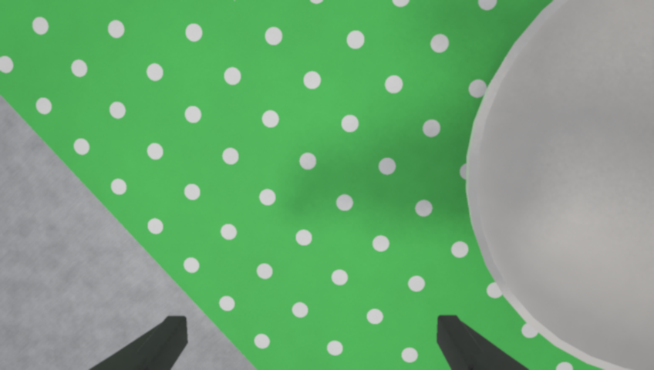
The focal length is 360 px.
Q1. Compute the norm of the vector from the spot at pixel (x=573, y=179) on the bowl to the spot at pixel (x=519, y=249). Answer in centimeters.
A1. Approximately 4.6 centimeters.

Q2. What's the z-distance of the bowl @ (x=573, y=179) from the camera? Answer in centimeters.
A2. Approximately 17.7 centimeters.

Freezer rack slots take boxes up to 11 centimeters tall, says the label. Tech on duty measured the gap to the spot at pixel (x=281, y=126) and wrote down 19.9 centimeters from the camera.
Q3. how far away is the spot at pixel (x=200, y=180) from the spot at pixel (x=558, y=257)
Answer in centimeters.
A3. Approximately 19.6 centimeters.

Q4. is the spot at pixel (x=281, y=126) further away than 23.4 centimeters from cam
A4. No.

